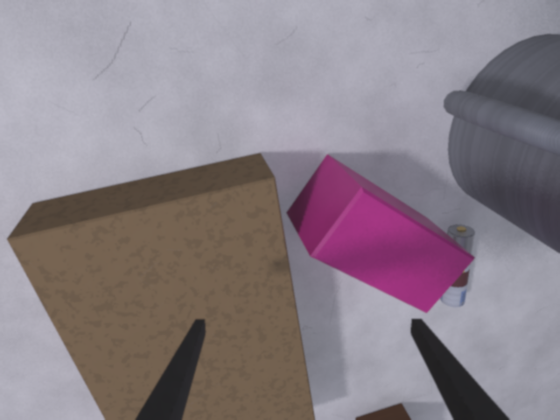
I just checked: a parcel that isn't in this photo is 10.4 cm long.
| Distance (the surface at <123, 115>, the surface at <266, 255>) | 8.4 cm |
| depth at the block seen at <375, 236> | 17.3 cm |
